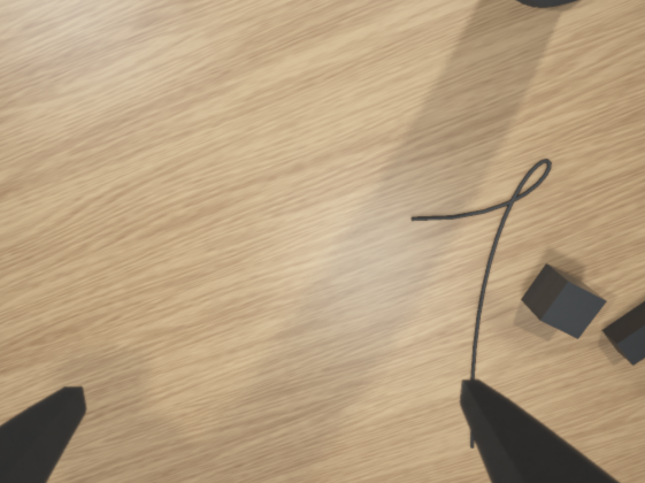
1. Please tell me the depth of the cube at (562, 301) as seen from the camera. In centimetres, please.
41.4 cm
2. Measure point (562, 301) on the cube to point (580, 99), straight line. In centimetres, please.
16.3 cm
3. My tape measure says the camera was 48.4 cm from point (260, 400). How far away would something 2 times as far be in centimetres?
96.8 cm
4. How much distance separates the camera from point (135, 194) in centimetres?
41.4 cm
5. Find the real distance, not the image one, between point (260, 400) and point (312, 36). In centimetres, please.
32.9 cm
